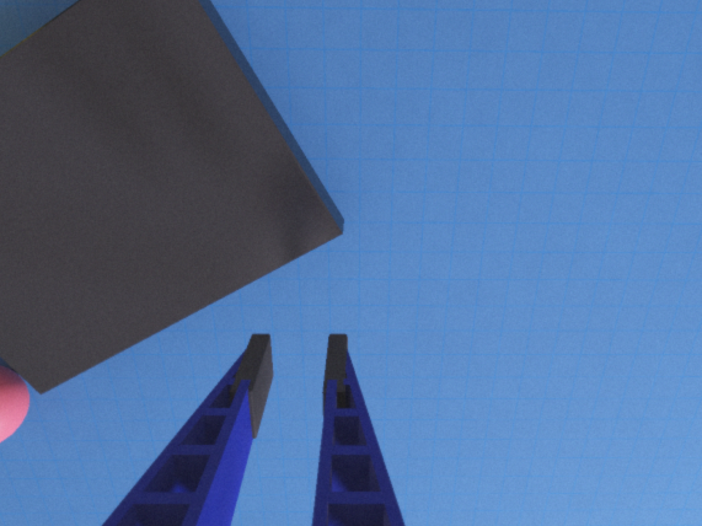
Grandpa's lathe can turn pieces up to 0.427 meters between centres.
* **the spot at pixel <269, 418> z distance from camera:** 0.254 meters
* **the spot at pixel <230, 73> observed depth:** 0.162 meters
